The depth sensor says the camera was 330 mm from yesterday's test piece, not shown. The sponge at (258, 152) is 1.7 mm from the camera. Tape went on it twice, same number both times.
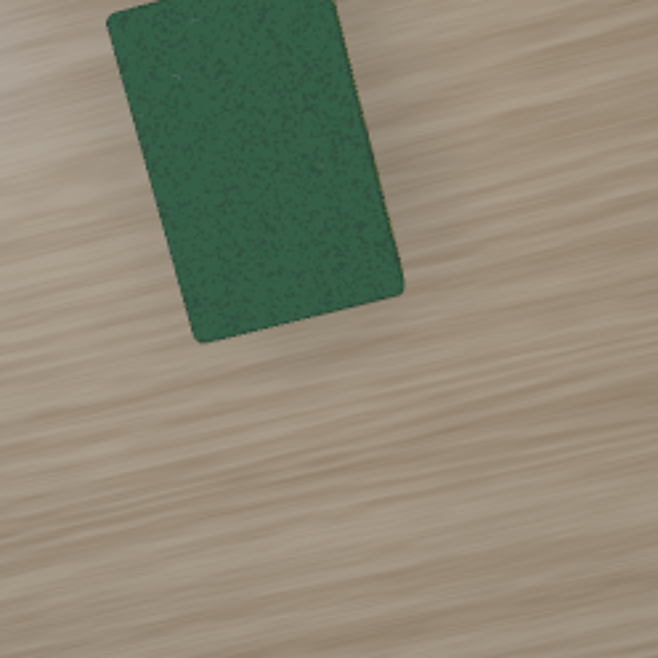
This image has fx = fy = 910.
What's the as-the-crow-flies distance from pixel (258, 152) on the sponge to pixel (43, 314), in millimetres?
104 mm

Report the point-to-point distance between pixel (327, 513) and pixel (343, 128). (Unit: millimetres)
138 mm

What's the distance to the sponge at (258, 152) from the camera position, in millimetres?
That 1.7 mm doesn't fit this picture. I'd estimate 262 mm.

